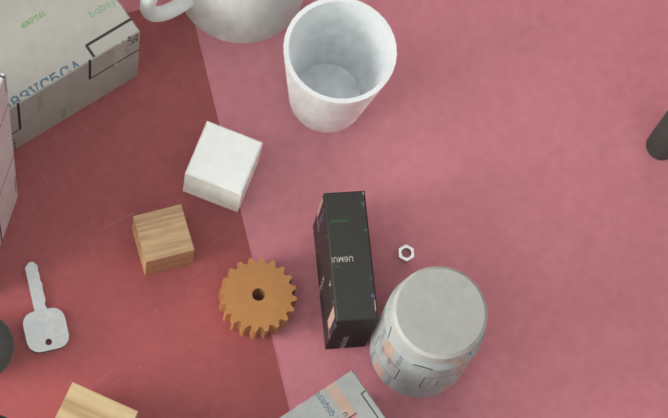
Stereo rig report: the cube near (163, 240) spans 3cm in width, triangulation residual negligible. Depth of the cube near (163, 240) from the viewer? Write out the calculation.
Real span = 3.0 cm (given)
Edges: (136, 246), (188, 233)
Span in the image = sqrt((188 - 136)^2 + (246 - 233)^2) = 54 px
Focal length ≈ 2210 px
Depth = focal length * real span / span in the image = 2210 * 3.0 / 54 = 122.8 cm
